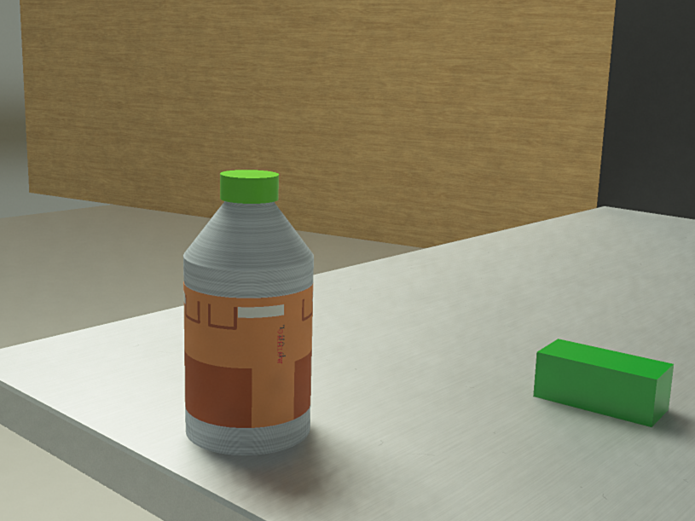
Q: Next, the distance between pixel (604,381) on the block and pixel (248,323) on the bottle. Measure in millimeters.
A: 217
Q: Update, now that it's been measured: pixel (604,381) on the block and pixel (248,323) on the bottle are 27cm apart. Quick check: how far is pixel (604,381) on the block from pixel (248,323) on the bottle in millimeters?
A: 270
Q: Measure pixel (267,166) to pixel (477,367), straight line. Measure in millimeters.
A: 5574
